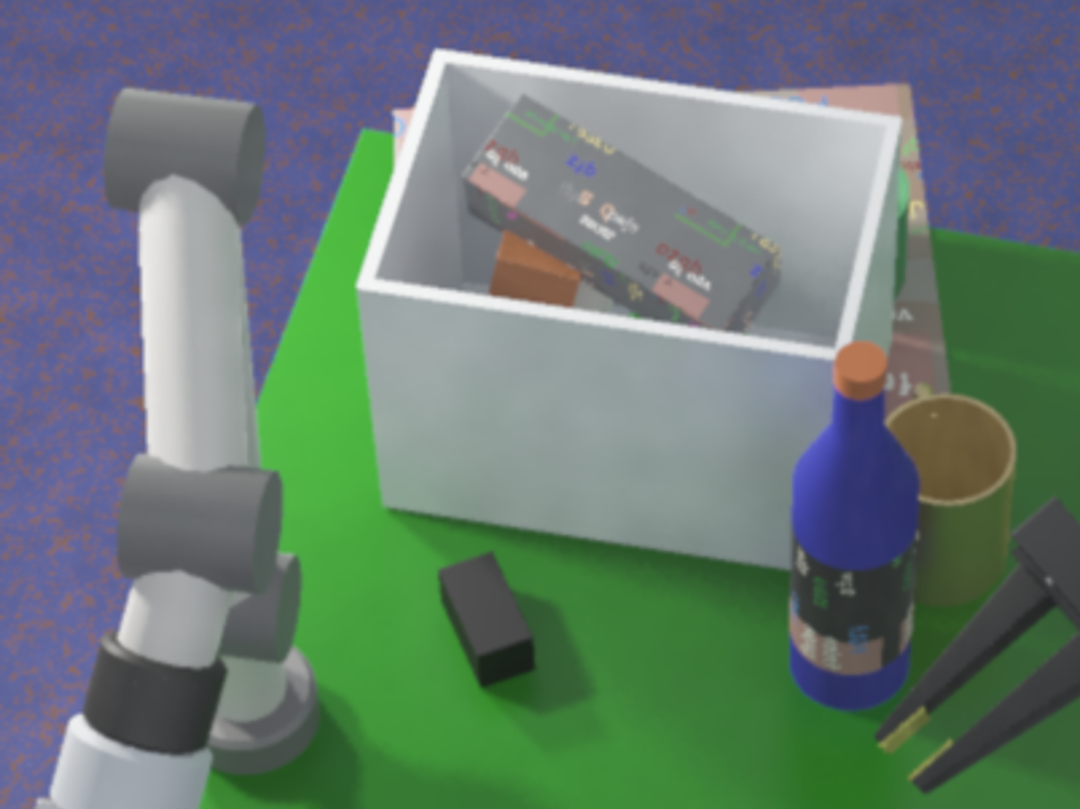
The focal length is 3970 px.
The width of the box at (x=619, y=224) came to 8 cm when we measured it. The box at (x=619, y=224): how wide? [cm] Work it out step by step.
Actual size ≈ 8.0 cm (given)
So the width is 8.0 cm.
